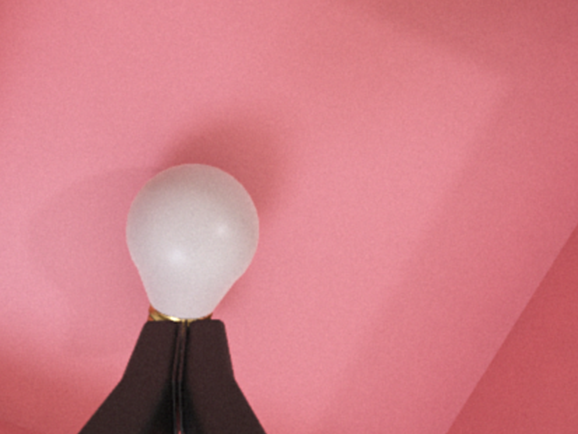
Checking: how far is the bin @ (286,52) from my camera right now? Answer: approximately 8.7 in
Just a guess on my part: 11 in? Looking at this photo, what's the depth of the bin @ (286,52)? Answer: approximately 8.7 in
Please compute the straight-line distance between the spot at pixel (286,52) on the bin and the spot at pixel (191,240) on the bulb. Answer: approximately 3.4 in
